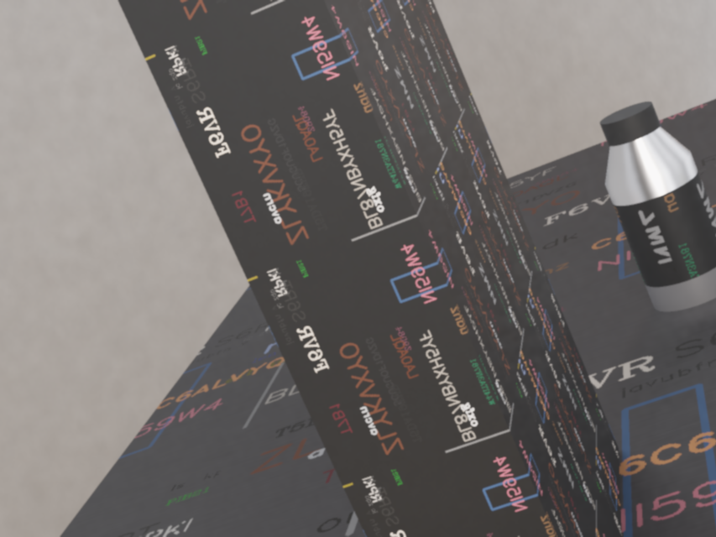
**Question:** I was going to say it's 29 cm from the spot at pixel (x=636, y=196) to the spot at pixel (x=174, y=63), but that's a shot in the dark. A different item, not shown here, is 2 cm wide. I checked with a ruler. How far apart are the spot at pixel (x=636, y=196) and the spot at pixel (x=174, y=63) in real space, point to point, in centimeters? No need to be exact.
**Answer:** 41 cm.

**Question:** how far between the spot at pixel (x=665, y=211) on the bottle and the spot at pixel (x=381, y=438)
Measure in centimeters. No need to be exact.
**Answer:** 37 cm.

